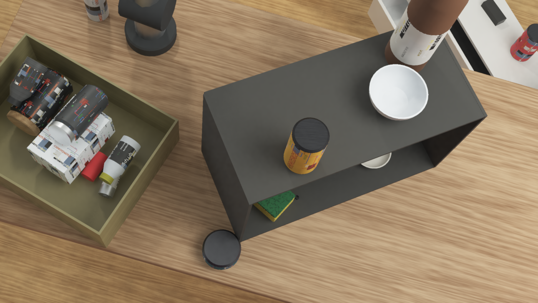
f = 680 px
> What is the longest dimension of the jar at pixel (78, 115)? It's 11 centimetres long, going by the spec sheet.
It's 11 centimetres.
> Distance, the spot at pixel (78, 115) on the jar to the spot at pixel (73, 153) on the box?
It comes to 7 centimetres.
